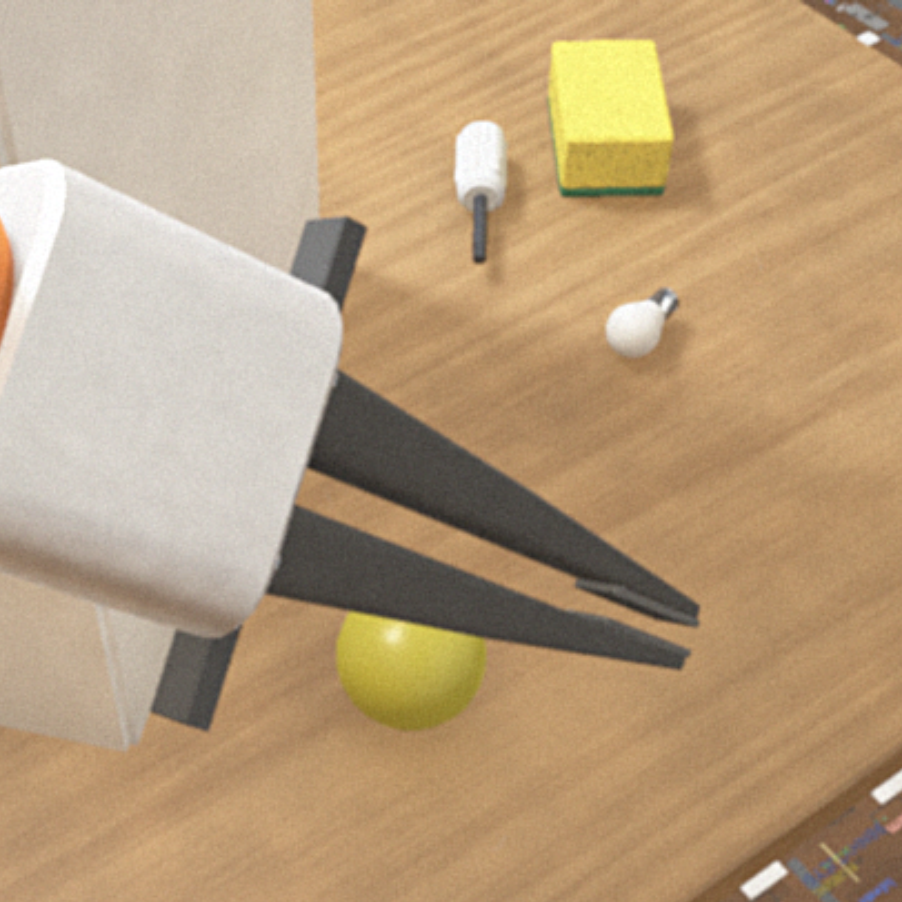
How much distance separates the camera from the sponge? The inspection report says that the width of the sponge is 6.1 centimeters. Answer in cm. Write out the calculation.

Actual span = 6.1 cm (as stated)
Opposite edges: (552, 121), (668, 117)
Span in pixels = √((668 − 552)² + (121 − 117)²) = 116 px
Focal length ≈ 1710 px
Distance = focal length × actual span / span in pixels = 1710 × 6.1 / 116 = 89.9 cm
